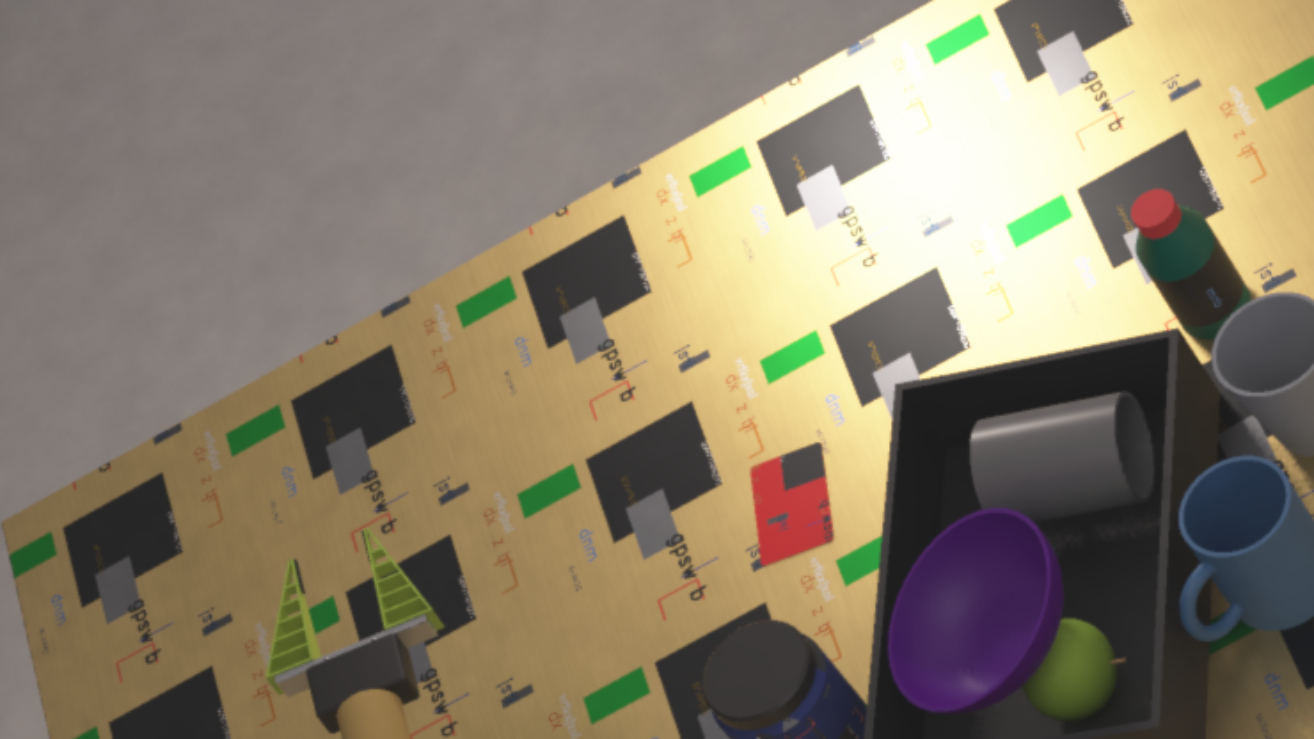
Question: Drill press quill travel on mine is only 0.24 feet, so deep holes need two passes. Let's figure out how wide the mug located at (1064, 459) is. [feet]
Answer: 0.2

